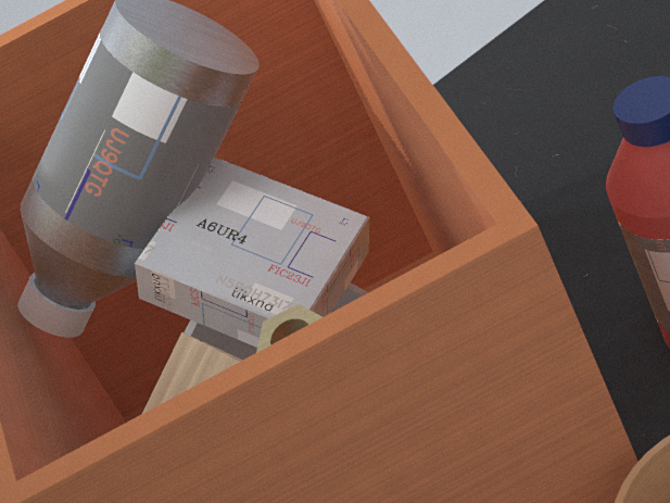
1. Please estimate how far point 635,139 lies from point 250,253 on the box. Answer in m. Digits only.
0.169
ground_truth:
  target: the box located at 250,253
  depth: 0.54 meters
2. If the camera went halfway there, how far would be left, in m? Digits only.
0.27
